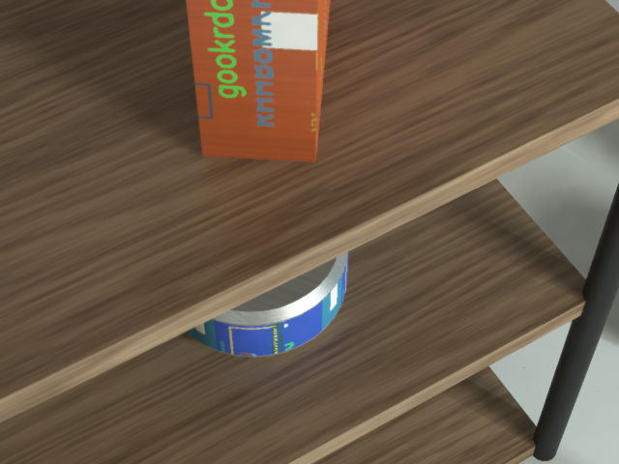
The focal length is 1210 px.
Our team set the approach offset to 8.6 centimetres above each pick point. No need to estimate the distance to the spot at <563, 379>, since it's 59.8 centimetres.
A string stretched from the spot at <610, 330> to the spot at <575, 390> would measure 12.5 centimetres.
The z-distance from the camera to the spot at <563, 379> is 59.8 centimetres.
